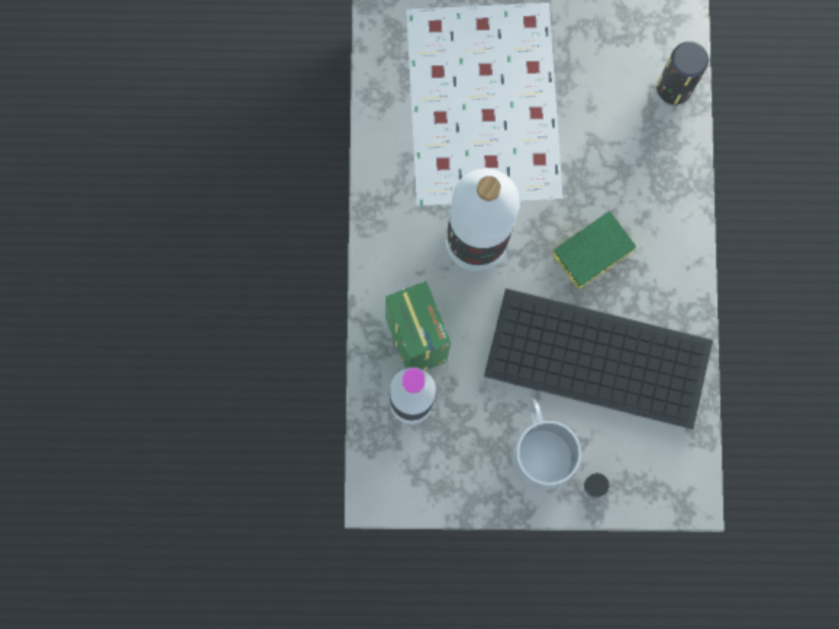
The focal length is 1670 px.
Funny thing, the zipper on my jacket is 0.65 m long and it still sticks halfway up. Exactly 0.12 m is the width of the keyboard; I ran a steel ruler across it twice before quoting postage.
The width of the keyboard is 0.12 m.
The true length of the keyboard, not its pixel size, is 0.28 m.
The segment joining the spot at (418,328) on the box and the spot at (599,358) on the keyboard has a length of 0.28 m.
